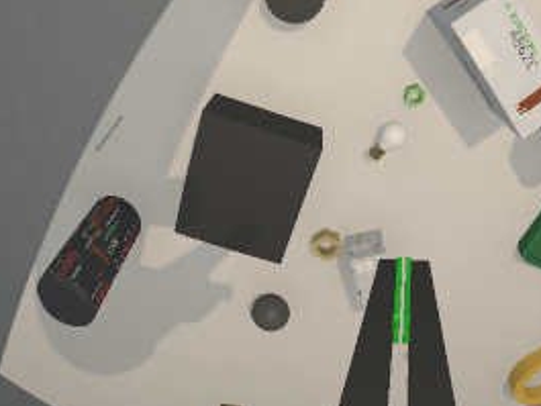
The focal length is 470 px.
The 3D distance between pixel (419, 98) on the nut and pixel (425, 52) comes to 4 cm.
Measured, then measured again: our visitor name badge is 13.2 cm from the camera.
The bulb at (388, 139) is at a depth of 37.6 cm.
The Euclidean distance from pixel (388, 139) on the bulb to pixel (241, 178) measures 12.4 cm.
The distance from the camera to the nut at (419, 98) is 37.3 cm.
